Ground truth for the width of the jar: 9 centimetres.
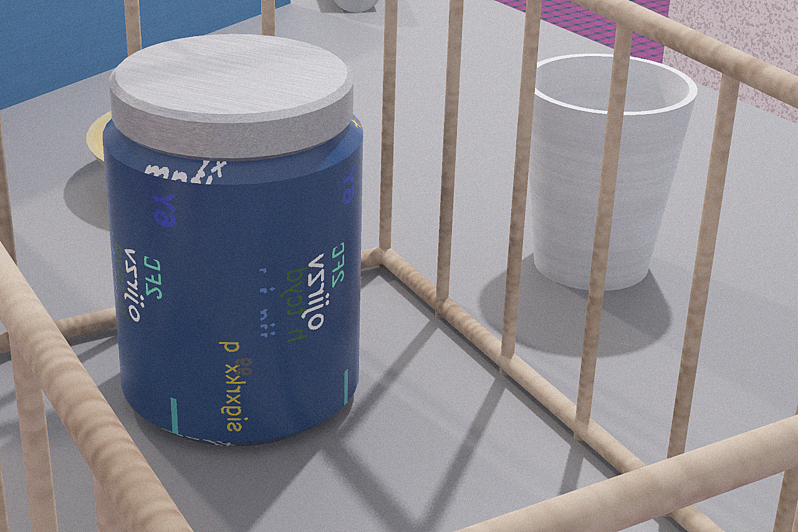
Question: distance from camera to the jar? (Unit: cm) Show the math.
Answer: True size ~ 9.0 cm (from the question)
Opposite edges: (110, 240), (361, 240)
Size in the image = 361 - 110 = 251 px
Focal length ~ 1400 px
Distance from the camera = focal length * true size / size in the image = 1400 * 9.0 / 251 = 50.2 cm
